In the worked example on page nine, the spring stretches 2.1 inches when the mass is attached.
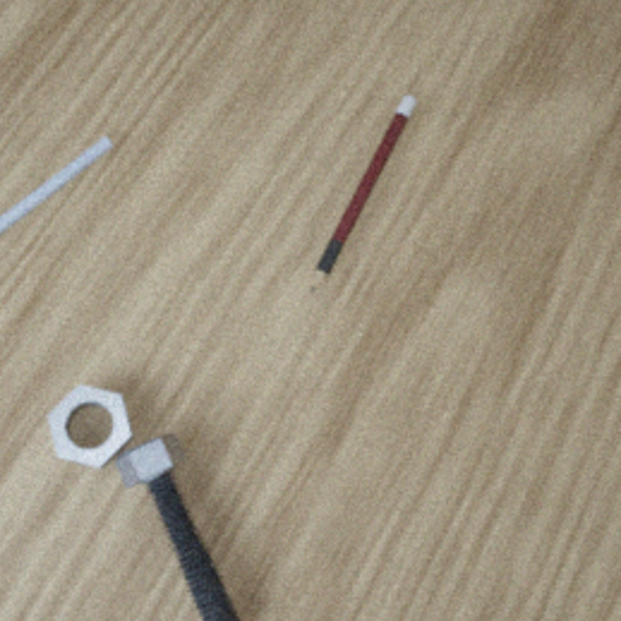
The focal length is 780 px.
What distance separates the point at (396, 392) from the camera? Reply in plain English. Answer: The distance between the lens and the point at (396, 392) is 15 inches.
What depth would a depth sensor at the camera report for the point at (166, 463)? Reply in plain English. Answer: The scene depth at the point at (166, 463) is 13 inches.
